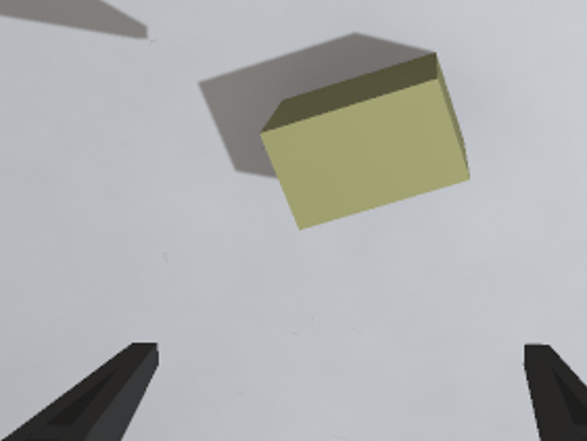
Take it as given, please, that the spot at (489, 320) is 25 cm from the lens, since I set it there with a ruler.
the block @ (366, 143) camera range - 20 cm
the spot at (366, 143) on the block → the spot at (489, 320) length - 9 cm
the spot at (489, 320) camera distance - 25 cm
